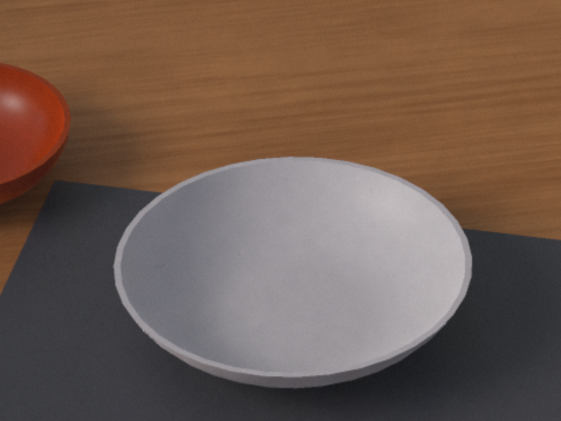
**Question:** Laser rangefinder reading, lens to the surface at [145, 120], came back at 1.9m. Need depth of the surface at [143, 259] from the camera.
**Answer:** 1.7m

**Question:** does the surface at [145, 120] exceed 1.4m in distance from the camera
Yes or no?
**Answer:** yes

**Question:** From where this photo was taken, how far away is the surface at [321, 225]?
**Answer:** 1.8m

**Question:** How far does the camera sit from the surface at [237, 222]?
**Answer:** 1.8m

